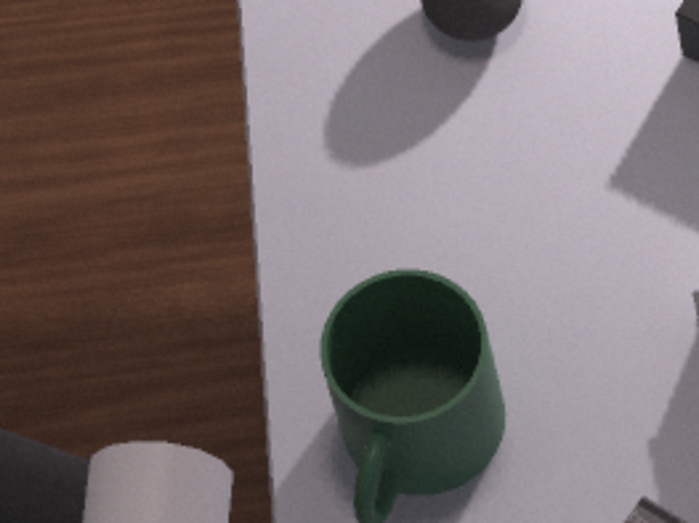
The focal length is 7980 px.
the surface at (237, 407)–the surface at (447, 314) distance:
2.7 ft
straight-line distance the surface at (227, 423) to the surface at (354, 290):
2.8 ft
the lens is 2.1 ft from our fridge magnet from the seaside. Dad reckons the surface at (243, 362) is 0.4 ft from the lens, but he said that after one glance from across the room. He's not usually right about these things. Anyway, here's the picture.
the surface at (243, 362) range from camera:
15 ft
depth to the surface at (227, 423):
14.9 ft
